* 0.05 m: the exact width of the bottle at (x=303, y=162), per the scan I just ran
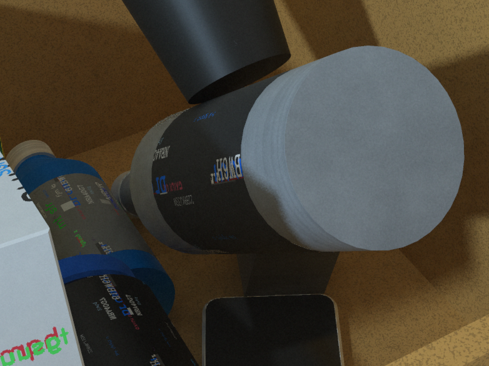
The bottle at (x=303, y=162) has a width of 0.05 m.
